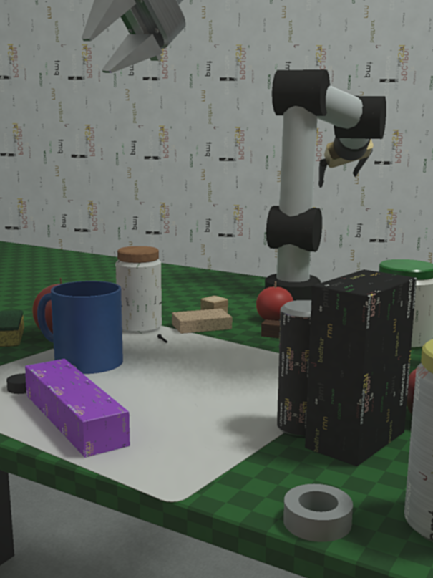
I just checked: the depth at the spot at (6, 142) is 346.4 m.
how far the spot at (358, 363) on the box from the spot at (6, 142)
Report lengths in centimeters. Roughly 314.8 centimeters
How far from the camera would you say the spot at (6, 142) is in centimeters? 346.4 m can't be right. It looks like about 346.4 centimeters.
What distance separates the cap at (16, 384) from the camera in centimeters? Roughly 82.6 centimeters
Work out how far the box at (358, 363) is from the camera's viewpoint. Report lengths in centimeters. Roughly 63.9 centimeters
